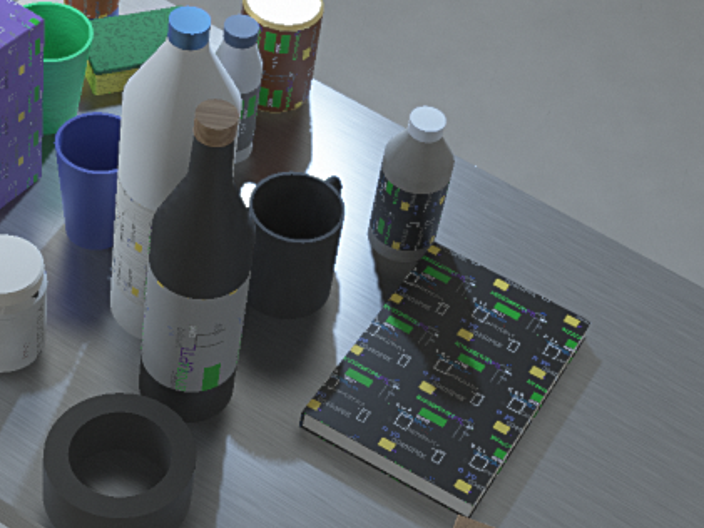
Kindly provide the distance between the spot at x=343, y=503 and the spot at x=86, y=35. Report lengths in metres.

approximately 0.48 m

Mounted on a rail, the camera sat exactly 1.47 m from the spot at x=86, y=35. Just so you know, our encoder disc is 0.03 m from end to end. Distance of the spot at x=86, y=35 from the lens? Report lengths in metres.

1.47 m

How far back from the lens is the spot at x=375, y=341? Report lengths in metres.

approximately 1.38 m

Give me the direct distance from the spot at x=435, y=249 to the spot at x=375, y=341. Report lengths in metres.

approximately 0.11 m

